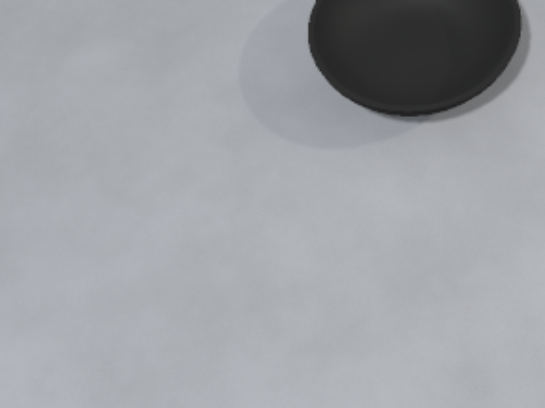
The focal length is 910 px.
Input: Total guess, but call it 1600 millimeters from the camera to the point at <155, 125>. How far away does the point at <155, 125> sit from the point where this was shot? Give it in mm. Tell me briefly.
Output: Close to 469 millimeters.
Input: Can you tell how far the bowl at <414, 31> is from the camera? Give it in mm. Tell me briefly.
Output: Roughly 468 millimeters.
